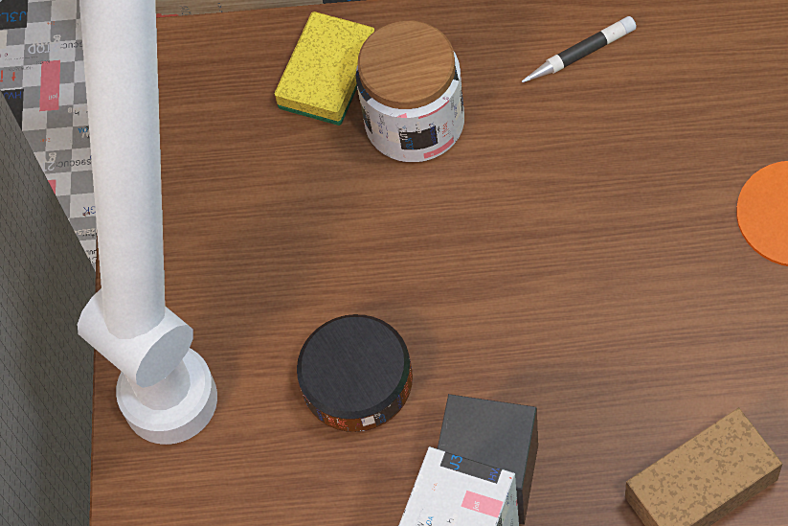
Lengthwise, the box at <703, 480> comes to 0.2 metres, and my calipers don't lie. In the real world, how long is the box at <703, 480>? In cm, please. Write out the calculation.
Real size ~ 20.0 cm (your figure)
There's nothing to calculate: the length is 20.0 cm.
